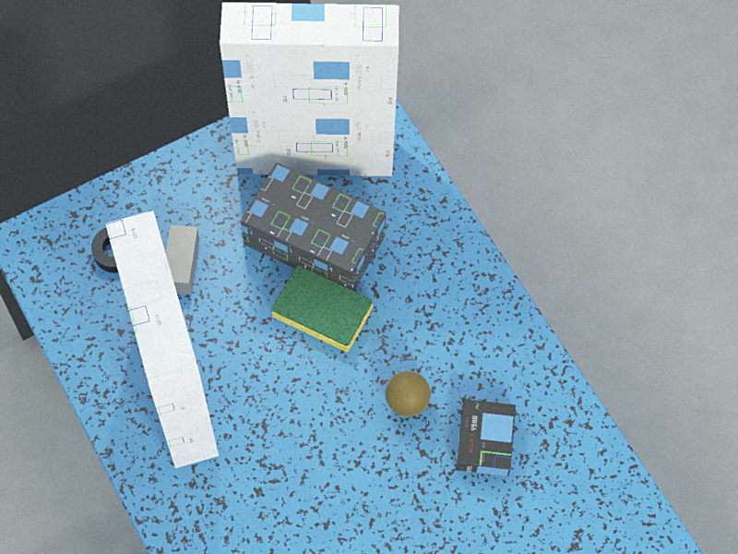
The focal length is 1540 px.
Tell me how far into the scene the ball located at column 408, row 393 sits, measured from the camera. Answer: 6.2ft.
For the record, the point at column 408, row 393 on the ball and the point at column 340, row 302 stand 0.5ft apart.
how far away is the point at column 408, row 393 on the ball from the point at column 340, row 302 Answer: 0.5ft.
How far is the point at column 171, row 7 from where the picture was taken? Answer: 6.7ft.
